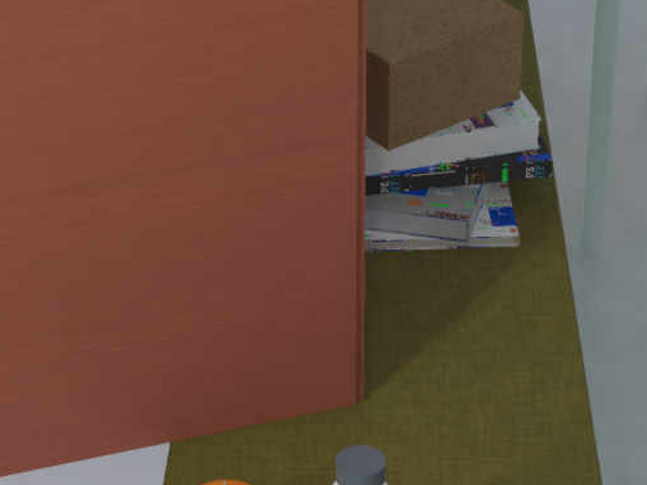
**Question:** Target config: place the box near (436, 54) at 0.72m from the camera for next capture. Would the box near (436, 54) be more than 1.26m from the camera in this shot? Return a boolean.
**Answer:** True

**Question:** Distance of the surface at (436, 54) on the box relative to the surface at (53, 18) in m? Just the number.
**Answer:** 0.44

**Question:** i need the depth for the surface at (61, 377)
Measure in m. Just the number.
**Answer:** 1.72

